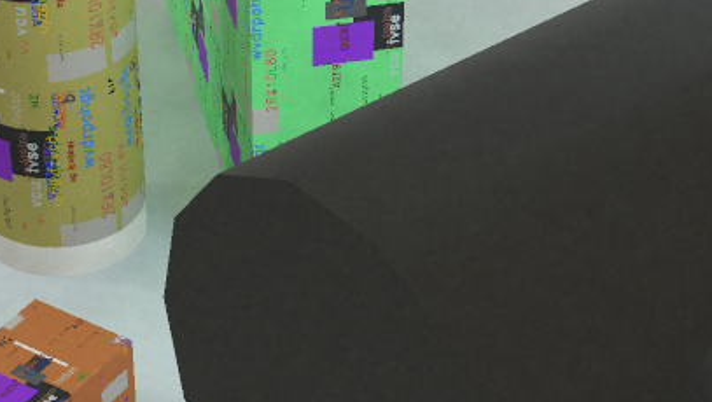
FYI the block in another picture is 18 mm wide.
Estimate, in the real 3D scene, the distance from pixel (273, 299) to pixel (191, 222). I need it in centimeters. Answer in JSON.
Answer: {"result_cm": 2.4}
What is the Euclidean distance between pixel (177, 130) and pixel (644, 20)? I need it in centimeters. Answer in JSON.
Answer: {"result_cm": 66.5}
